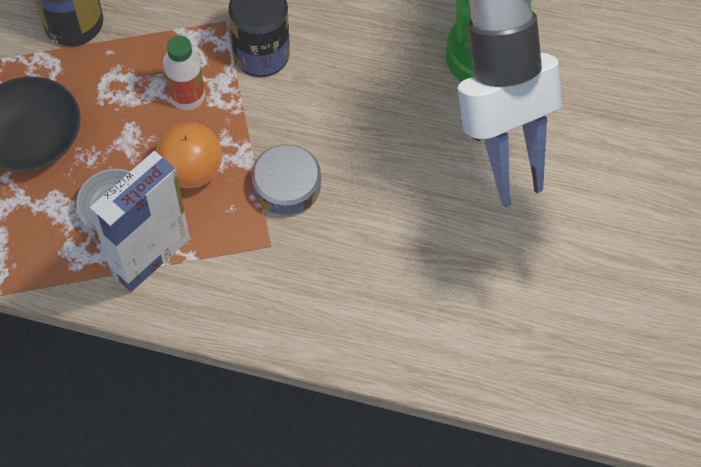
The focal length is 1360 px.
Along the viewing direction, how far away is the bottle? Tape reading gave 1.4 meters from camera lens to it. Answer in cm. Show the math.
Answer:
Distance = 140.0 cm, as given
There's nothing to calculate: the depth is 140.0 cm.
